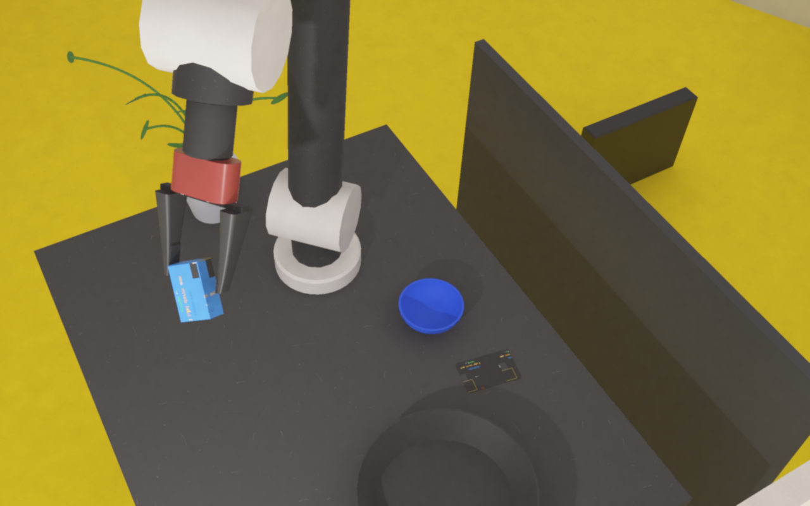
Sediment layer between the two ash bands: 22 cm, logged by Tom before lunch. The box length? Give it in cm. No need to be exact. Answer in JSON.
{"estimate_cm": 6}
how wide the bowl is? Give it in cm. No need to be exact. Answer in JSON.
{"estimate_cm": 10}
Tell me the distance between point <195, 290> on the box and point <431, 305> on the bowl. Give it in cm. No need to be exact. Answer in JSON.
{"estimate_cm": 52}
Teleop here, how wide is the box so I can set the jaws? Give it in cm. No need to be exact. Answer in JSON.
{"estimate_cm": 5}
